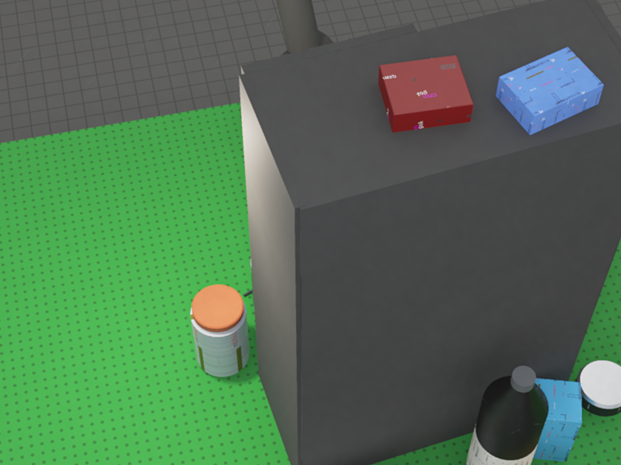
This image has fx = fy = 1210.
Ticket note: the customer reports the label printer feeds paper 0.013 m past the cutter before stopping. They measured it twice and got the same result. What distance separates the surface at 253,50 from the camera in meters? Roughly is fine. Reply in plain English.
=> Approximately 3.4 m.
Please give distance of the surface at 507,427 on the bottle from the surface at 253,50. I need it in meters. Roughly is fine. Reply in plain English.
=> Estimated: 2 m.
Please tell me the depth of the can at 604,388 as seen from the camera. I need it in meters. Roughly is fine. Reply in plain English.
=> I'd say 1.8 m.
